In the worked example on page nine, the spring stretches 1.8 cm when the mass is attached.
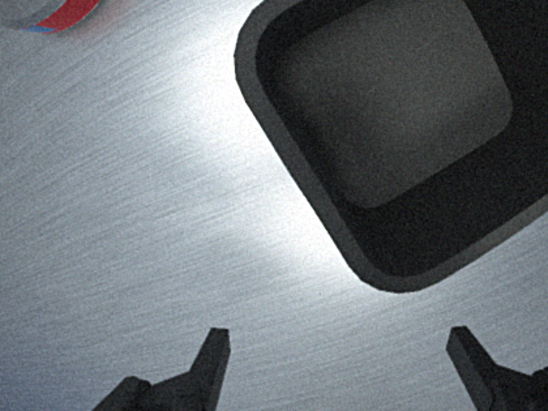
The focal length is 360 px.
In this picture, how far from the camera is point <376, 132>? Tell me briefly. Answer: It's roughly 17.1 cm from the lens.
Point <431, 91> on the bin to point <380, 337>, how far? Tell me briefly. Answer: My estimate is 14.8 cm.
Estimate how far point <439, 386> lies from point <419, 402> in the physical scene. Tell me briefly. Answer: That's roughly 2 cm.
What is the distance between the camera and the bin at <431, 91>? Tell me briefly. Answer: Its depth is about 16.3 cm.
